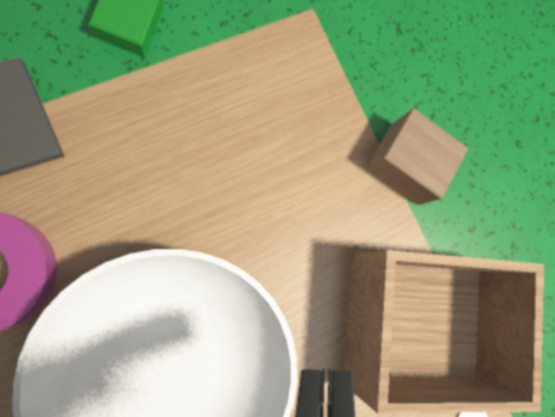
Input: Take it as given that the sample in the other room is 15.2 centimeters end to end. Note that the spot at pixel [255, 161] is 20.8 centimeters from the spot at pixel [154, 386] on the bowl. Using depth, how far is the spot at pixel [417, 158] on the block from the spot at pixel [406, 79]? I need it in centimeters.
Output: 10.7 centimeters.
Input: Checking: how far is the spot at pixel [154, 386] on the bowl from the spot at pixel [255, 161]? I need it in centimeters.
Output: 20.8 centimeters.
